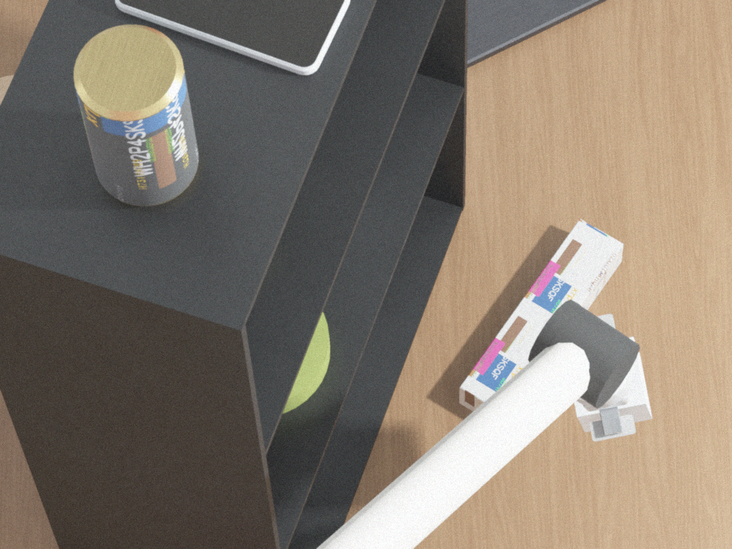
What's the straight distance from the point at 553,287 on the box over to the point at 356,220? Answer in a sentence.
The straight-line distance between the point at 553,287 on the box and the point at 356,220 is 0.46 metres.
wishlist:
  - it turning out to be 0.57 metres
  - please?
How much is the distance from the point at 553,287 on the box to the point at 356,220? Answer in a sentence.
In the real scene, the point at 553,287 on the box and the point at 356,220 are separated by 0.46 metres, point to point.
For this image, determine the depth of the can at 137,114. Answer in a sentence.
In camera coordinates, the can at 137,114 has a depth of 1.67 metres.
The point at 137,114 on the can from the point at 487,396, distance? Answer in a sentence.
Going straight from the point at 137,114 on the can to the point at 487,396 covers 0.8 metres.
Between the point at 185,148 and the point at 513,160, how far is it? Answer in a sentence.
Taking depth into account, the point at 513,160 and the point at 185,148 are 0.84 metres apart.
